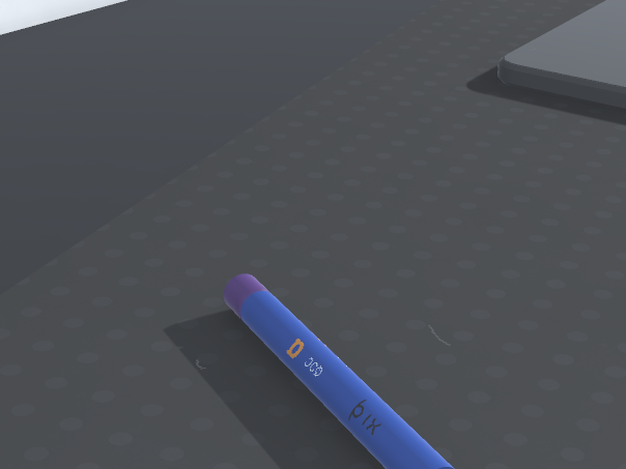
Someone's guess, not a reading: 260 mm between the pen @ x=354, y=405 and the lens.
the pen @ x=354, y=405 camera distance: 267 mm.
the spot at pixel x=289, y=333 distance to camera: 292 mm.
